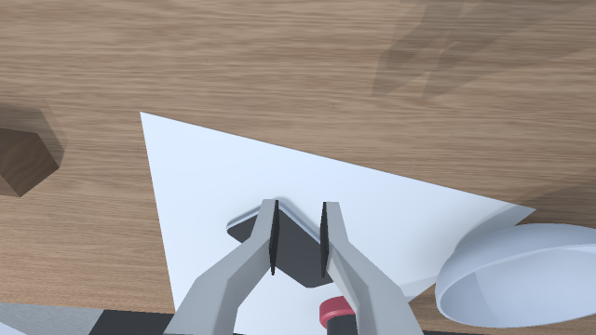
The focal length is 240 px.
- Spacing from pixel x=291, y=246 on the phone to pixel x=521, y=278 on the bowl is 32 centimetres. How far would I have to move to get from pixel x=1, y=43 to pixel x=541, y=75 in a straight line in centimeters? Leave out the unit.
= 40.5
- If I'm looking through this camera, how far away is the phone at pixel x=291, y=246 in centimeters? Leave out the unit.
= 31
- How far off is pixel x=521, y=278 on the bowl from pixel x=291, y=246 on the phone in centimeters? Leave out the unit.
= 32
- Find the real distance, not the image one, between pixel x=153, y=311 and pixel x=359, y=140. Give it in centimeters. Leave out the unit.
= 58.3
